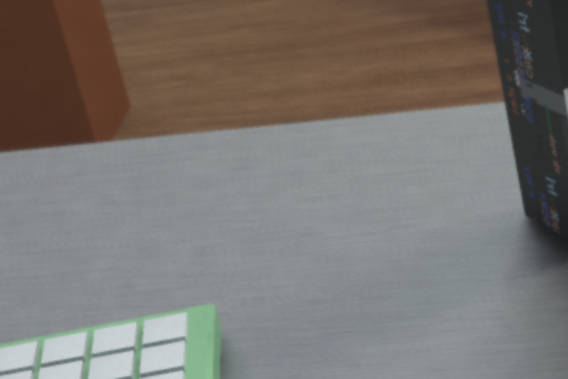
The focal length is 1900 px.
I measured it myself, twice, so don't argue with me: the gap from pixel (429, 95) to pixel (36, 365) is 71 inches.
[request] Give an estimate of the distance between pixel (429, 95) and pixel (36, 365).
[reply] 71 inches
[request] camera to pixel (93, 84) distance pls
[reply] 98.4 inches
